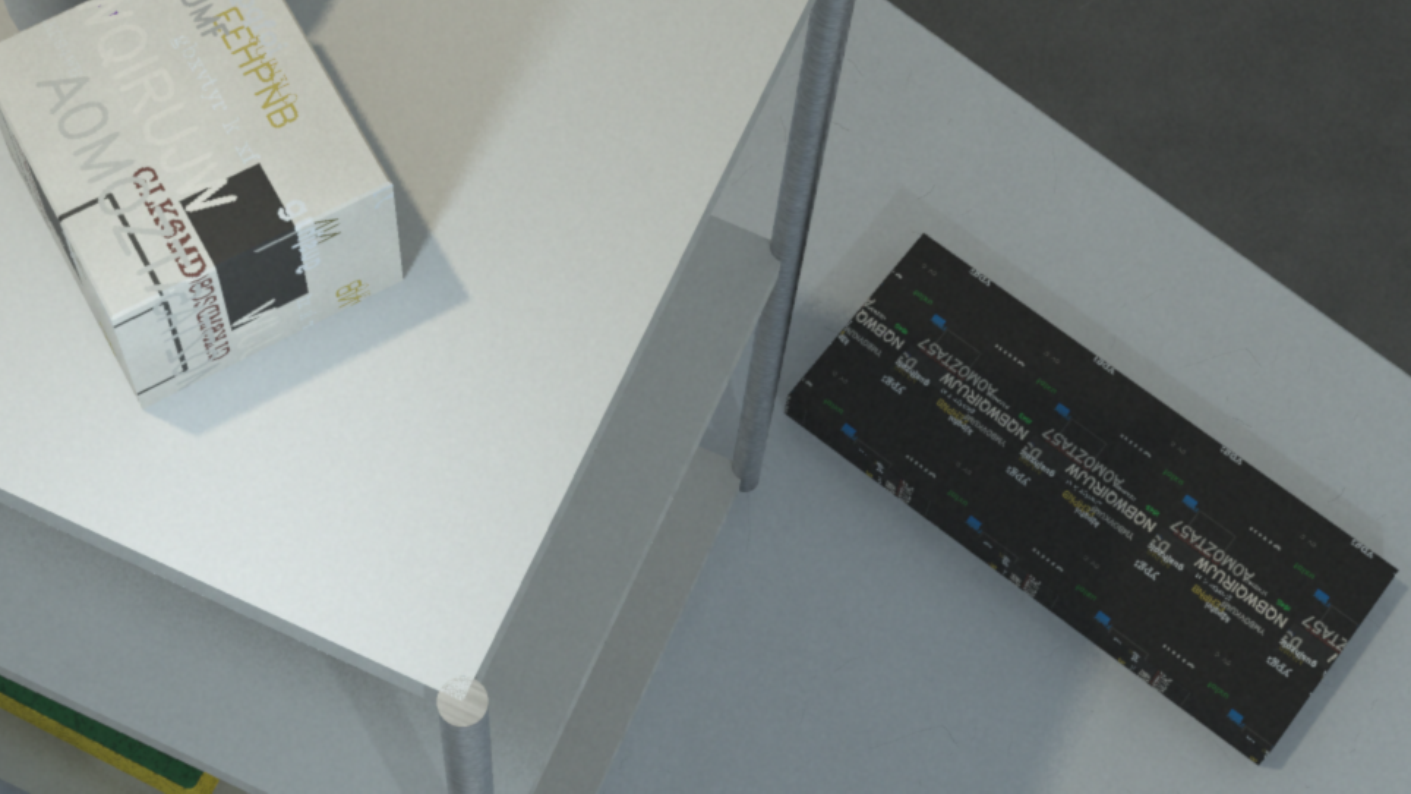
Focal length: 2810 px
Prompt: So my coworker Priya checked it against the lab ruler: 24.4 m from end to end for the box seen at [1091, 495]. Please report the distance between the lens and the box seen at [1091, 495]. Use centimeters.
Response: Roughly 118.1 cm

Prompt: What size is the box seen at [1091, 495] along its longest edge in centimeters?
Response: I think there's been a mix-up: it looks like 24.4 cm, not 24.4 m.

